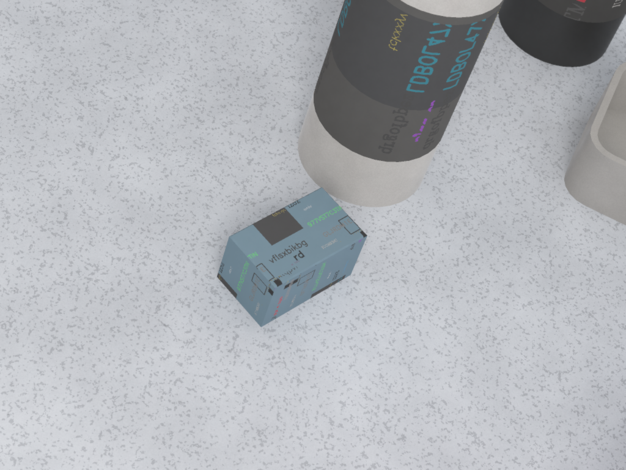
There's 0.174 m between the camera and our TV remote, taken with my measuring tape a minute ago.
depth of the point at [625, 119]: 0.919 m
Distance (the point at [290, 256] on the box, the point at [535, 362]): 0.148 m
